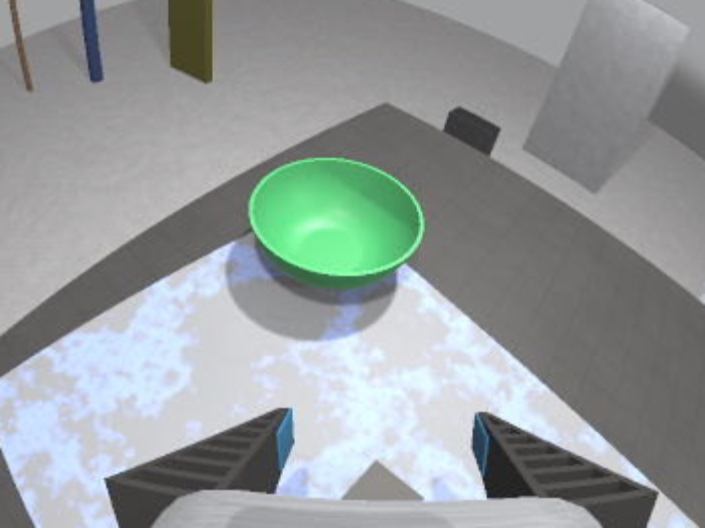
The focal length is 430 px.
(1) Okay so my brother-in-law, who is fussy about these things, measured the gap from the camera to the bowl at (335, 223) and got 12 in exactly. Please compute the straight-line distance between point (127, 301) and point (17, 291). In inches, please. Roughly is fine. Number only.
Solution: 42
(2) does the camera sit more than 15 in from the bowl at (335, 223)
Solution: No.
